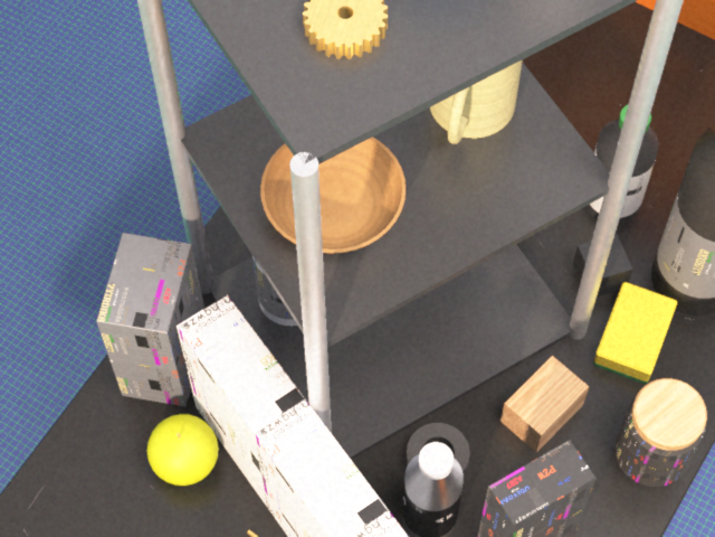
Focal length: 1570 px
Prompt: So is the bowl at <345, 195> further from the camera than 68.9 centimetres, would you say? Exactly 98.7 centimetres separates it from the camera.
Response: yep

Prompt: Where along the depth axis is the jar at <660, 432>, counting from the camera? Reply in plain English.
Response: 106.4 centimetres.

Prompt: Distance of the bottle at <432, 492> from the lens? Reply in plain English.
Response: Depth: 103.2 centimetres.

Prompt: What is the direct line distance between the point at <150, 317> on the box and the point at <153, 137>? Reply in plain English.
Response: 82.6 centimetres

